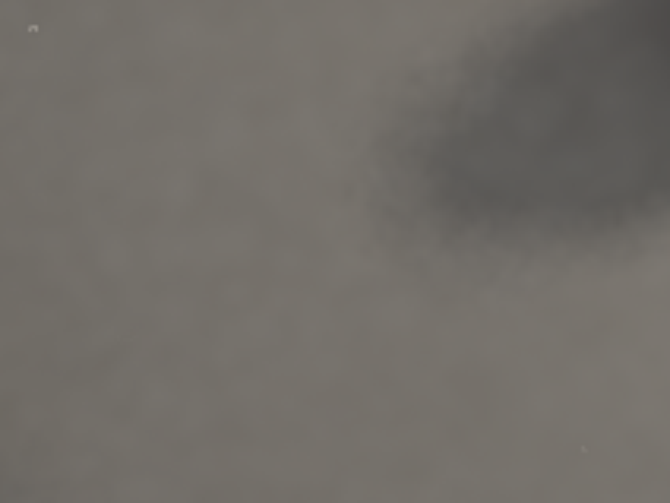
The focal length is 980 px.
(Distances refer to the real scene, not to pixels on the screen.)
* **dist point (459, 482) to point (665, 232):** 5.7 cm
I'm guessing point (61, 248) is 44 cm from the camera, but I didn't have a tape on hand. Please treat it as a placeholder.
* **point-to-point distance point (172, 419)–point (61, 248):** 3.6 cm
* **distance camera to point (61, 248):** 17.9 cm
